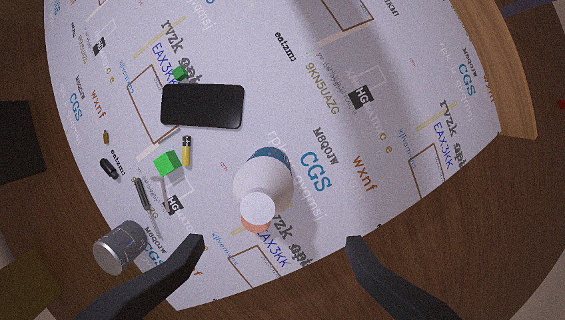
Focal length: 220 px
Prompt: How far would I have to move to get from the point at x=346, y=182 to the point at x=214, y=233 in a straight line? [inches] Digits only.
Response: 10.1

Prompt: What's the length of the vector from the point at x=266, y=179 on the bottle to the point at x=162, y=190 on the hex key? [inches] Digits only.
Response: 10.2

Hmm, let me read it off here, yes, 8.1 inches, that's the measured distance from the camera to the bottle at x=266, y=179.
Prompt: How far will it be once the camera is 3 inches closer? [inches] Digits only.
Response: 5.1

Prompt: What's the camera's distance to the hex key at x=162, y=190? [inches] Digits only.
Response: 14.1

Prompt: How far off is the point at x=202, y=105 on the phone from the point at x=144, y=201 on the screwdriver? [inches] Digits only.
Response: 8.4

